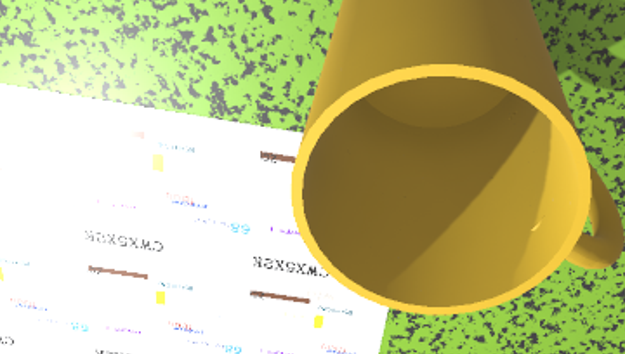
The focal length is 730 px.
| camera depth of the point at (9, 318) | 0.39 metres |
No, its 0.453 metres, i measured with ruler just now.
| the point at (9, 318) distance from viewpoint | 0.453 metres |
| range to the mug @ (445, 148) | 0.325 metres |
